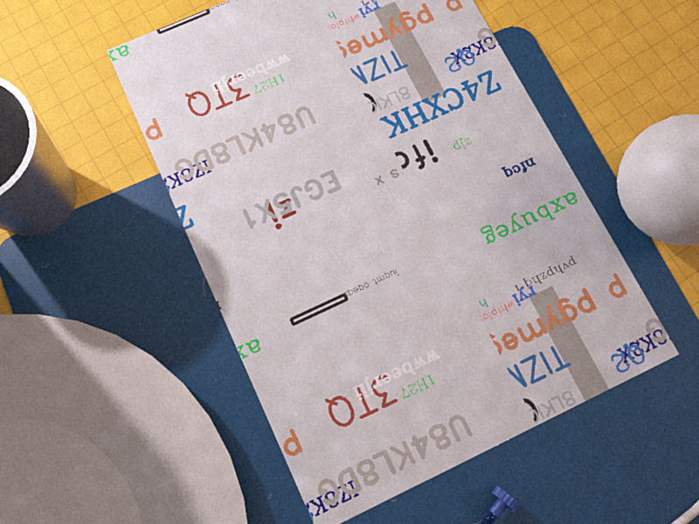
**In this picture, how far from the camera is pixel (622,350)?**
approximately 38.7 cm

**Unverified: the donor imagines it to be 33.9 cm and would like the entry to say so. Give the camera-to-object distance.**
approximately 38.7 cm

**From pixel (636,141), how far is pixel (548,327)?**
approximately 10.6 cm

